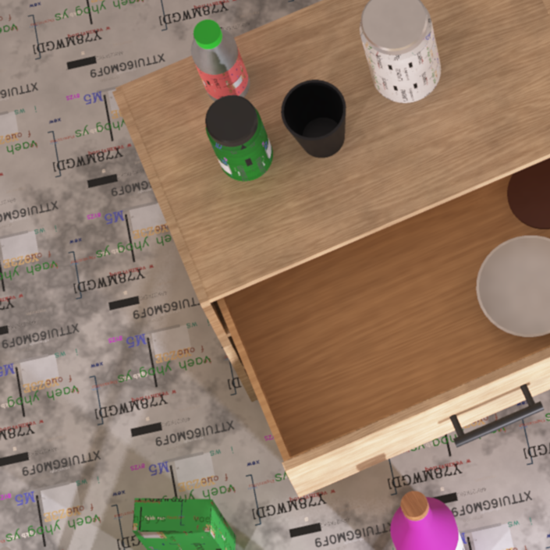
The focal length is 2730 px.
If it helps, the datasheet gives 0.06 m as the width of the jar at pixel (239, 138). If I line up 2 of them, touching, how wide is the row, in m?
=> 0.12 m
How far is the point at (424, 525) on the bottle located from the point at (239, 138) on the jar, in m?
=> roughly 0.49 m
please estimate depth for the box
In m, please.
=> roughly 3.17 m
